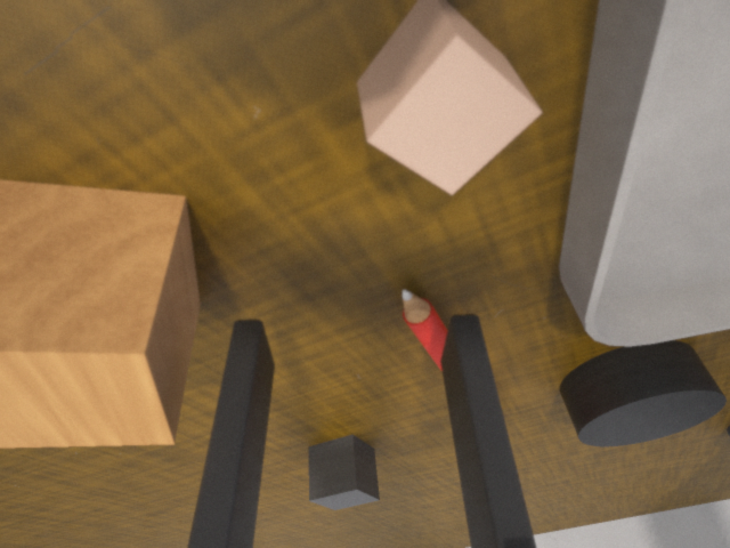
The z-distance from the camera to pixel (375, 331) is 16.1 cm.
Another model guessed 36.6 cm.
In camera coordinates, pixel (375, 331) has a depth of 16.1 cm.
